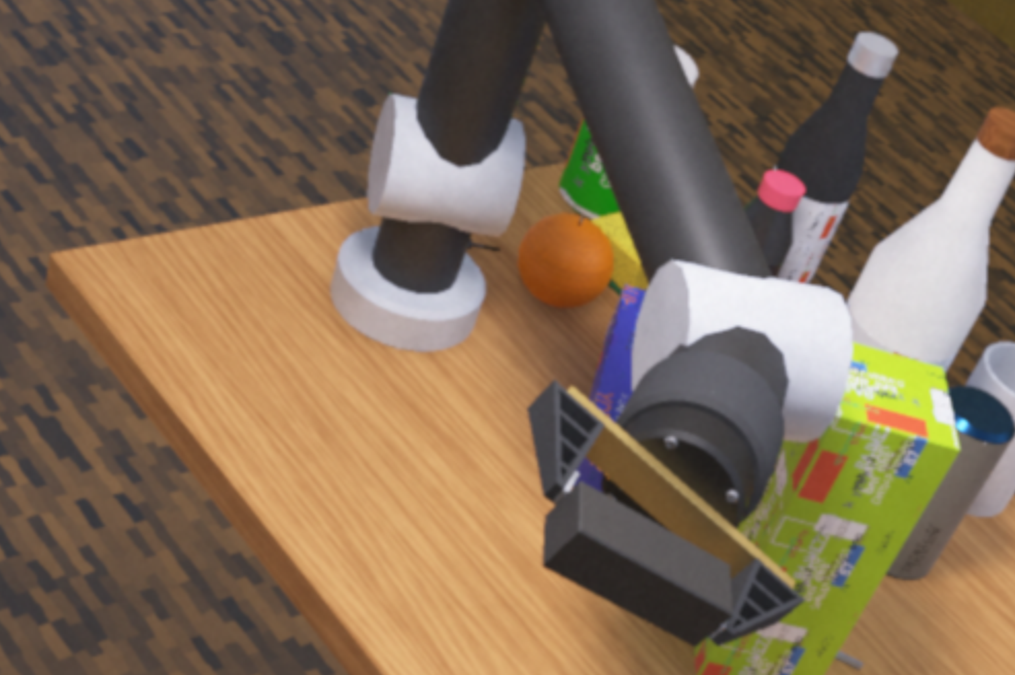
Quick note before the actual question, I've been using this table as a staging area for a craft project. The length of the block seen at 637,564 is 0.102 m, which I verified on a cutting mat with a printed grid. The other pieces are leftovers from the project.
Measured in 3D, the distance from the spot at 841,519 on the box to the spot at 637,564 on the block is 0.365 m.
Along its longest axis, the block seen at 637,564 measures 0.102 m.
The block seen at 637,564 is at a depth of 0.802 m.
